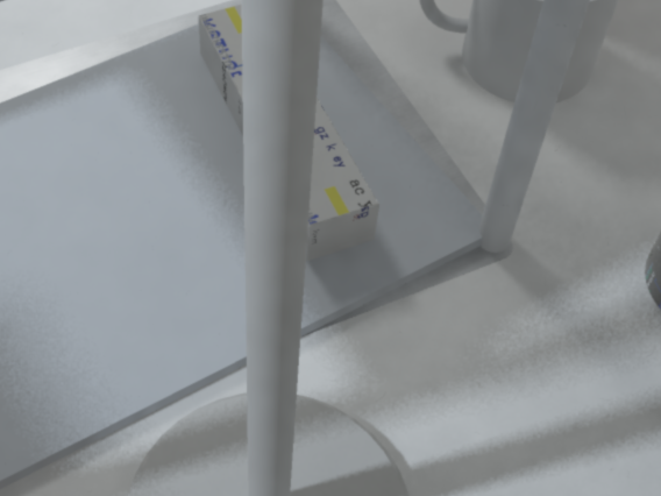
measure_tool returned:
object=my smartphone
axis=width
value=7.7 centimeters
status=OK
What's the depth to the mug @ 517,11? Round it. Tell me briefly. Estimated at 69 centimeters.
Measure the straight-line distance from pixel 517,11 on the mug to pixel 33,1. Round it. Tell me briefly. My estimate is 35 centimeters.
